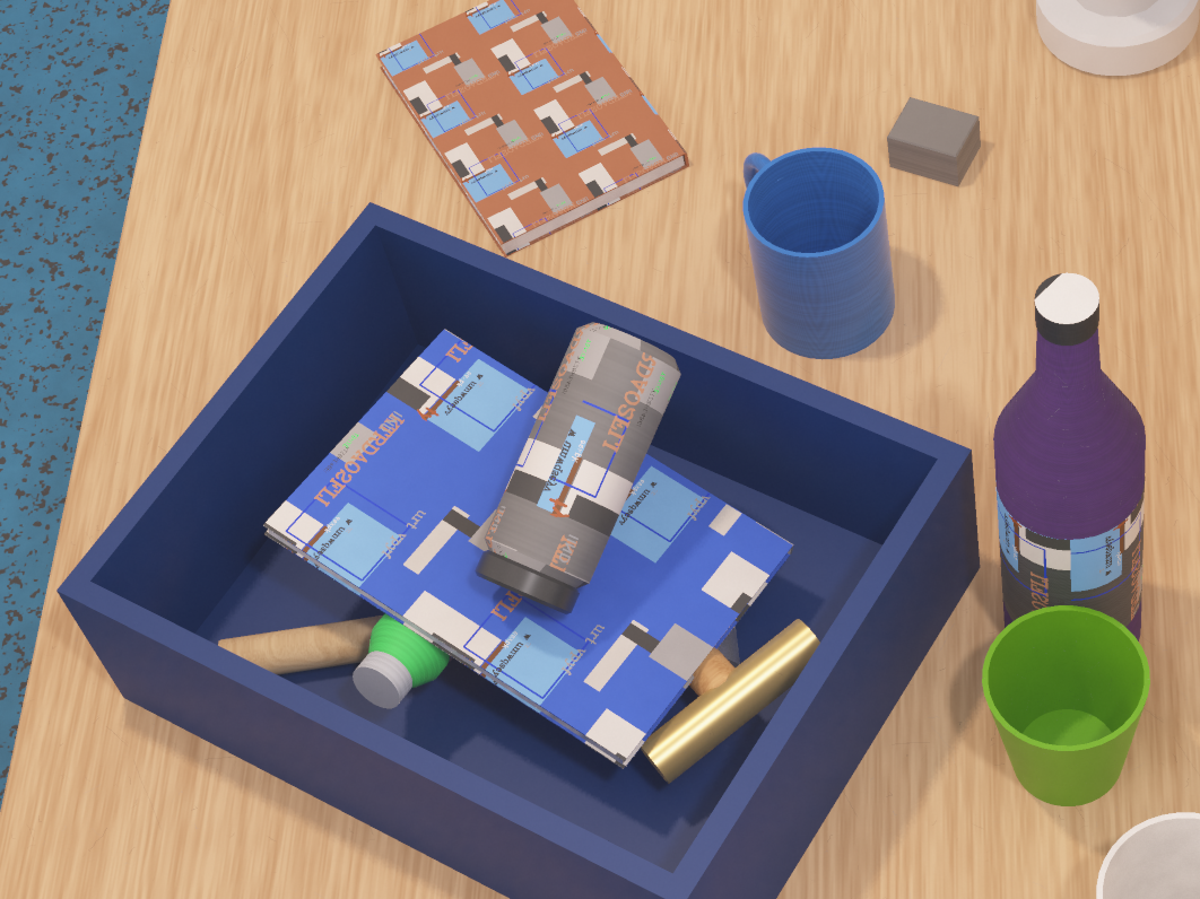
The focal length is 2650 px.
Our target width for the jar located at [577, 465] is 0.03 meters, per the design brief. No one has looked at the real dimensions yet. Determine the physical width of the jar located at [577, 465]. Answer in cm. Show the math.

Depth ≈ 140.2 cm
Endpoints: (525, 443), (630, 489)
Apparent size = √((630 − 525)² + (489 − 443)²) = 115 px
Real size = depth × apparent size / focal length = 140.2 × 115 / 2650 = 6.1 cm
